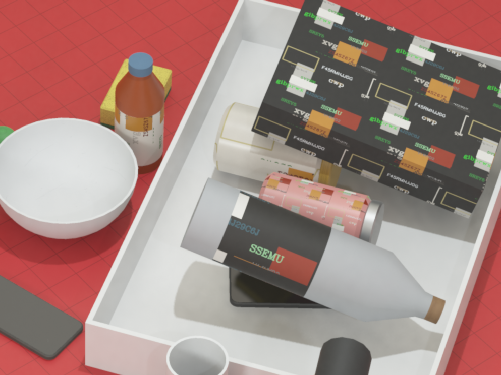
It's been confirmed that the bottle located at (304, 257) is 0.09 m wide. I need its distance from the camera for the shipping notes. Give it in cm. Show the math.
True span = 9.0 cm (given)
Endpoints: (303, 297), (331, 227)
Span in the image = √((331 − 303)² + (297 − 227)²) = 75 px
Focal length ≈ 2690 px
Distance = focal length × true span ÷ span in the image = 2690 × 9.0 ÷ 75 = 322.8 cm
